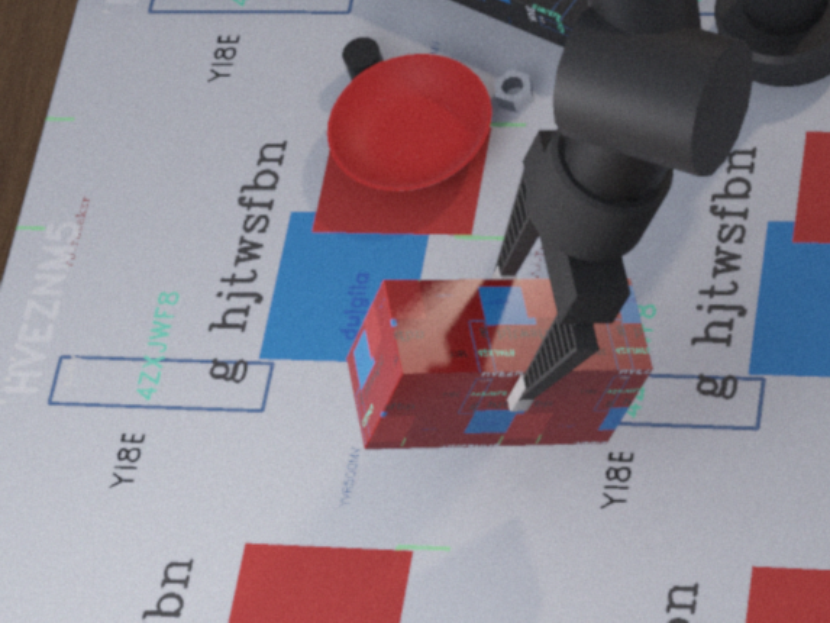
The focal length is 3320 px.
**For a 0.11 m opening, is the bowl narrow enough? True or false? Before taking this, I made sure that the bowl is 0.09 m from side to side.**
true

